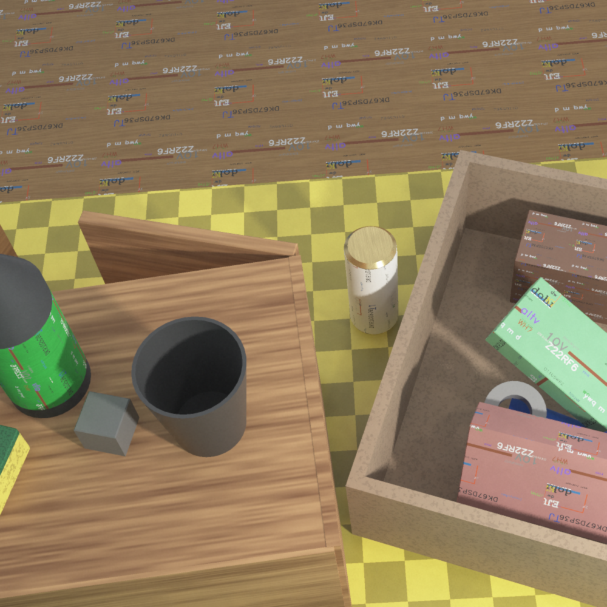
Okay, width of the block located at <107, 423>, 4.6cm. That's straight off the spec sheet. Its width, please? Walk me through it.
Real size ≈ 4.6 cm (given)
No estimate is needed, so the answer is 4.6 cm.
